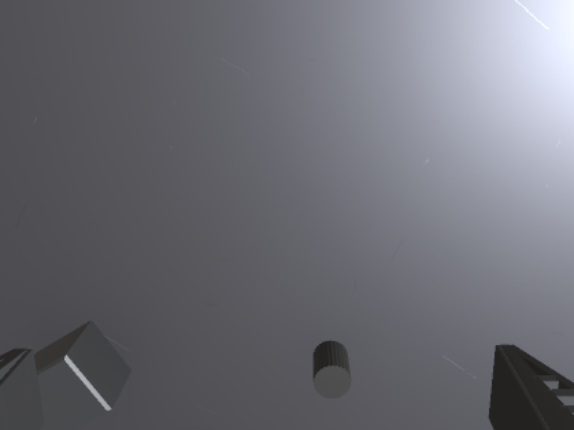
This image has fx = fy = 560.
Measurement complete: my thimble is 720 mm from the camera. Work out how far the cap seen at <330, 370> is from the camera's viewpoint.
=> Somewhere near 255 mm.
